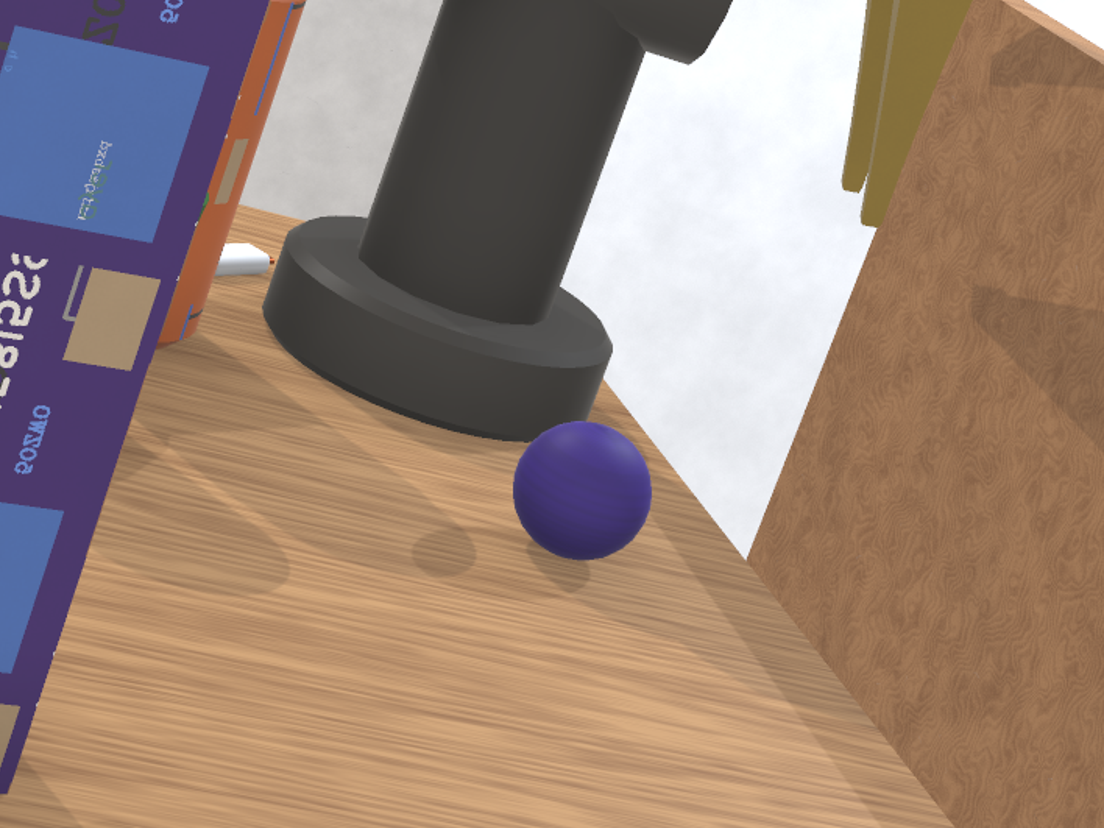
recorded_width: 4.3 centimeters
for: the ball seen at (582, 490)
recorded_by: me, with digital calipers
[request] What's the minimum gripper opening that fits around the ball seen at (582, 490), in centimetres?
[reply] 4.3
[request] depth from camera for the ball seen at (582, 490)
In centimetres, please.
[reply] 92.9
